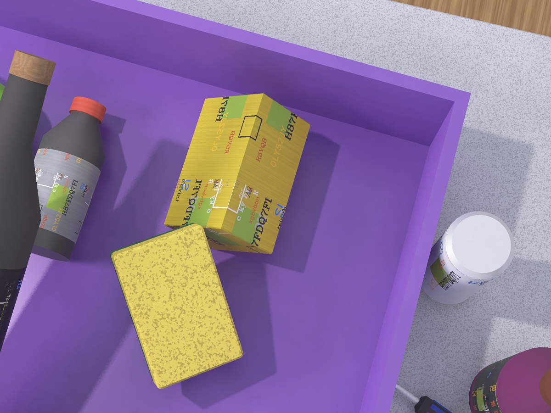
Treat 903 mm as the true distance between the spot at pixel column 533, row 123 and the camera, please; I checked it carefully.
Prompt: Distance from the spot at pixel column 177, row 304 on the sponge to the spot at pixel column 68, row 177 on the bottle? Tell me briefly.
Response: It comes to 151 mm.

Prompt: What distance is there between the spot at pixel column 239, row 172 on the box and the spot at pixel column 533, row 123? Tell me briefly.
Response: Straight line: 298 mm.

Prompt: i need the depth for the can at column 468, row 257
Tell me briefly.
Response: The camera is 733 mm from the can at column 468, row 257.

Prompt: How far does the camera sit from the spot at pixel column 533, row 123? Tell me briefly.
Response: The depth is 903 mm.

